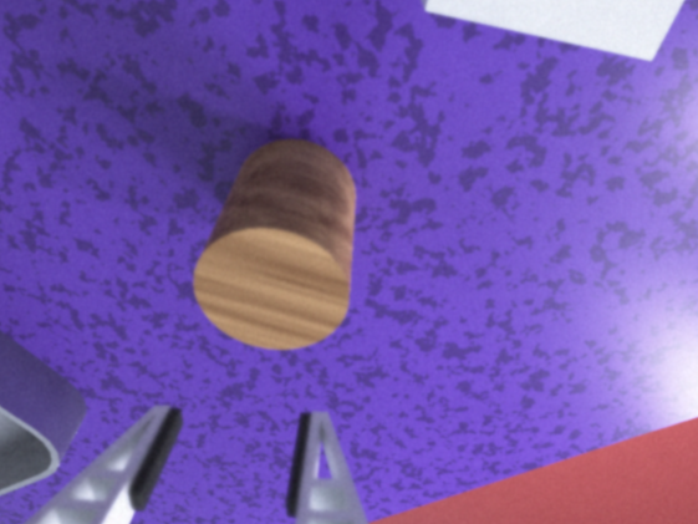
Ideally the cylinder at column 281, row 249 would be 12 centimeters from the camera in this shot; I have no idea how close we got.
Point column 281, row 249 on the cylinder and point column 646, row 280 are 14.2 centimeters apart.
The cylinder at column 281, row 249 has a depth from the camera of 12.4 centimeters.
